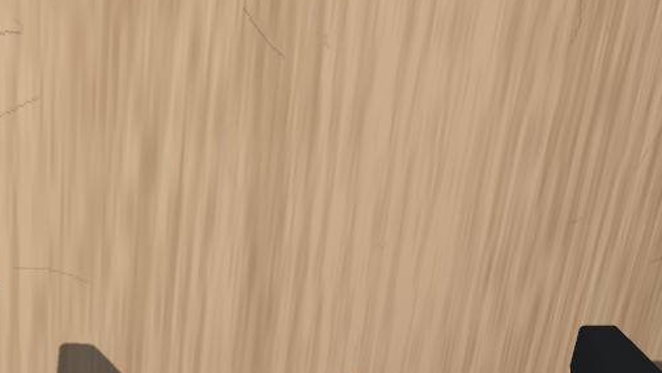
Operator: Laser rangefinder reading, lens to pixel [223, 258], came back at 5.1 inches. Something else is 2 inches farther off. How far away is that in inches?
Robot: 7.1 inches
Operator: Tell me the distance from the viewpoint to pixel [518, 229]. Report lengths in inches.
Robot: Approx. 5.8 inches
